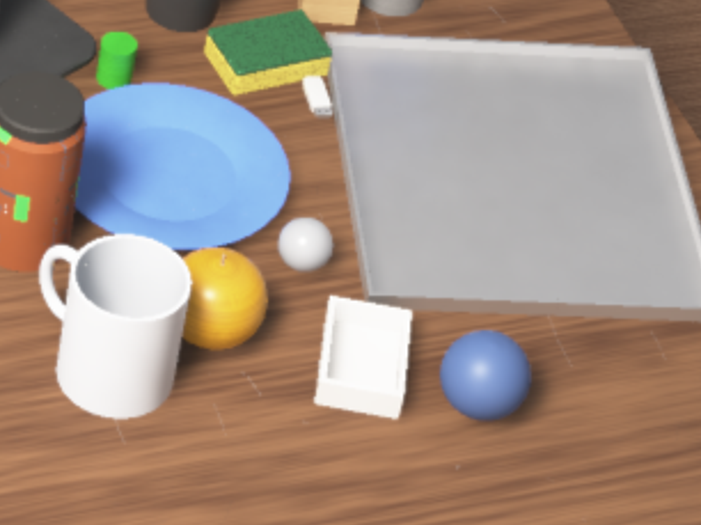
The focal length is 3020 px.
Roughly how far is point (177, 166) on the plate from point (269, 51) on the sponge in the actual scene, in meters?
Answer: 0.15
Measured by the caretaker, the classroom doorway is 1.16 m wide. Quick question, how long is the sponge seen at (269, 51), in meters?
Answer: 0.1
